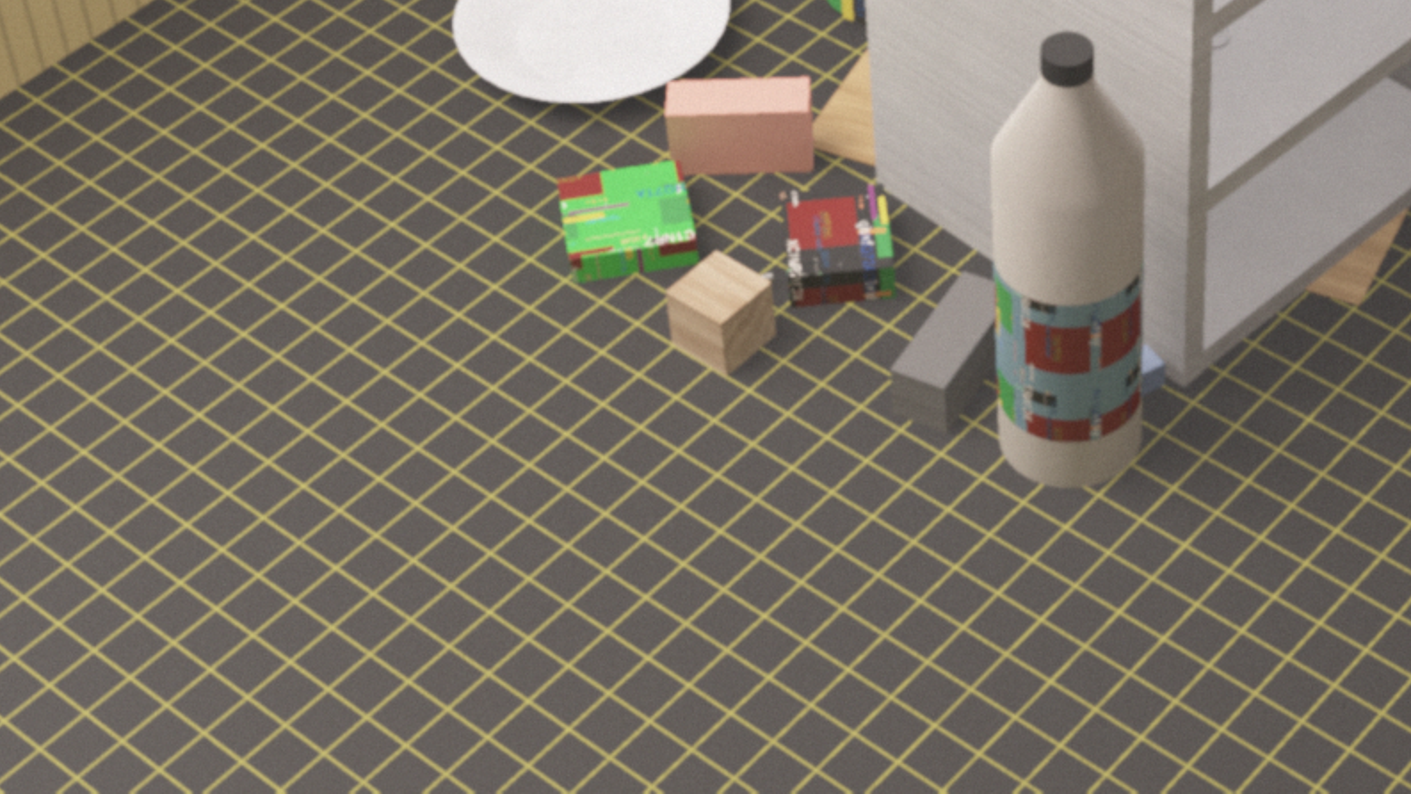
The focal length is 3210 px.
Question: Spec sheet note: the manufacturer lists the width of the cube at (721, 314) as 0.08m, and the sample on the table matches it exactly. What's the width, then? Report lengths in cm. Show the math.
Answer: Real span = 8.0 cm, as given
Answer: 8.0 cm
